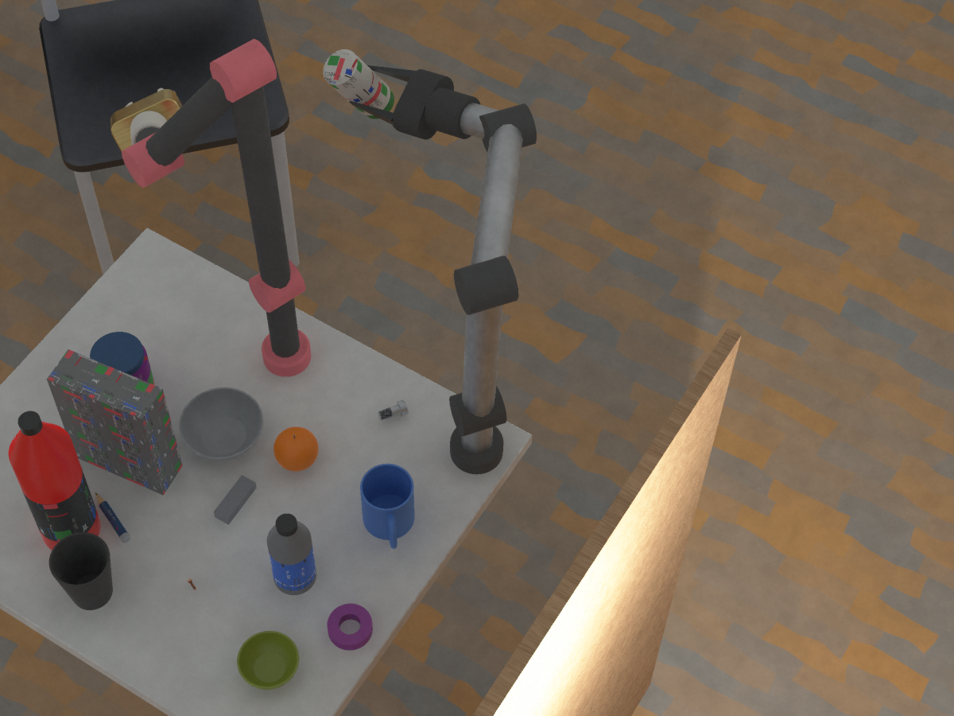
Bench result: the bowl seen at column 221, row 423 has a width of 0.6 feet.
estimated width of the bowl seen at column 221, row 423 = 0.6 feet.
